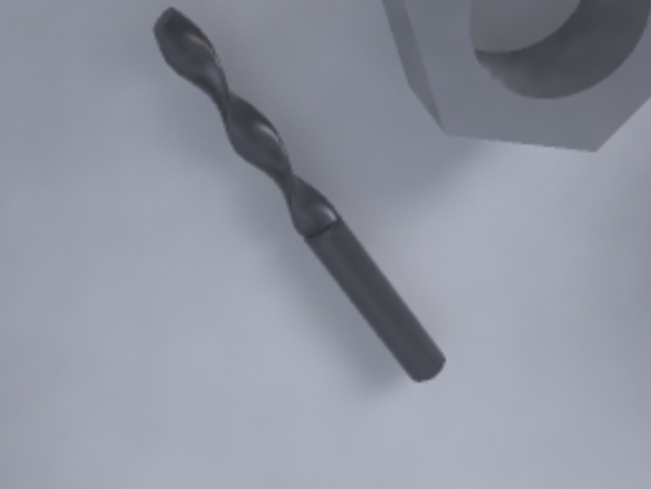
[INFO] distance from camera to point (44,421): 20.1cm
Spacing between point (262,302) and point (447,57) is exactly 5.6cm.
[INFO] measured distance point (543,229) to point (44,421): 8.9cm
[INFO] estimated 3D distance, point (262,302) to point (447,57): 5.6cm
